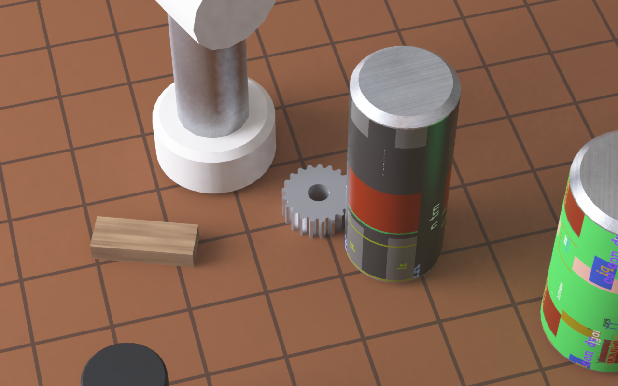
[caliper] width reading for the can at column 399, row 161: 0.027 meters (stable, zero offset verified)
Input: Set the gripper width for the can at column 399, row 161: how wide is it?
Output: 0.027 meters
